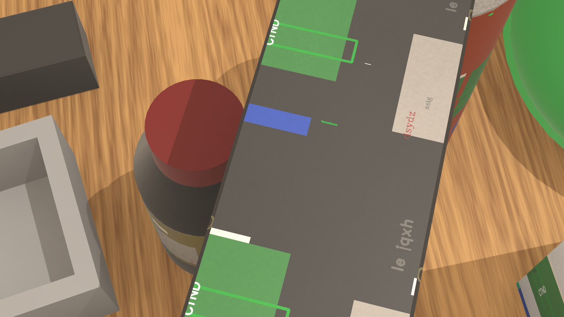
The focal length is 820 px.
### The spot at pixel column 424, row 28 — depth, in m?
The spot at pixel column 424, row 28 sits about 0.173 m away.

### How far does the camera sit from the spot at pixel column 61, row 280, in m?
Maybe 0.28 m.

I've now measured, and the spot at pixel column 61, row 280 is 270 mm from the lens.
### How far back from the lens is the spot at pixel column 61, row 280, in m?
It's 0.27 m away.

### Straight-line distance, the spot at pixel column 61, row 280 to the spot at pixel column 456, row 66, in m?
It comes to 0.162 m.

